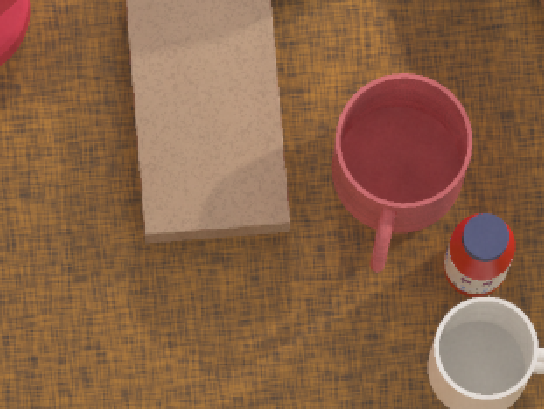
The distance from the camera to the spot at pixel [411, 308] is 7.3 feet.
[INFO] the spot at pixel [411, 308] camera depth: 7.3 feet
